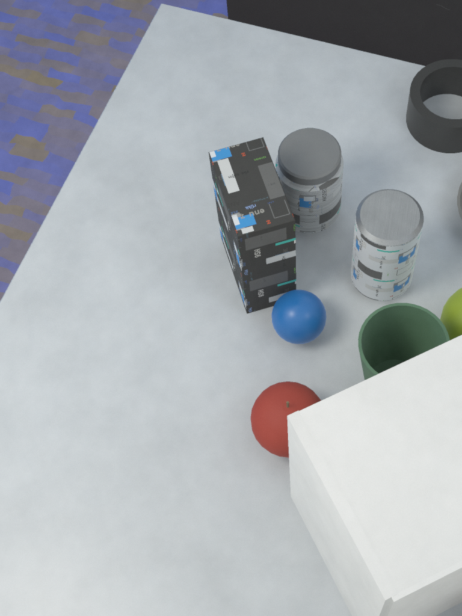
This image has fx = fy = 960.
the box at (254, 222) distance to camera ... 900 mm
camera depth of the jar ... 984 mm
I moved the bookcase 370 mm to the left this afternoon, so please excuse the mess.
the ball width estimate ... 55 mm
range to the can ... 927 mm
